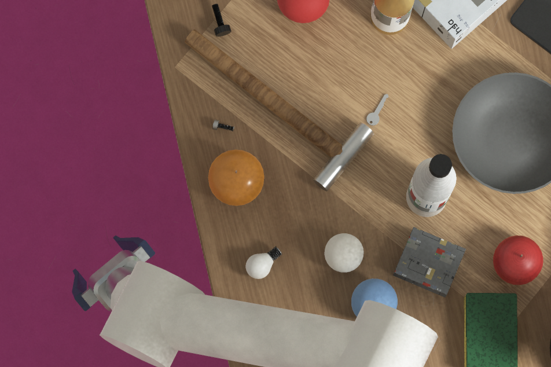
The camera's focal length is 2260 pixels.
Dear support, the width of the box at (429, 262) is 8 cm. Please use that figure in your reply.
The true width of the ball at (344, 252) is 5 cm.
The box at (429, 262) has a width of 8 cm.
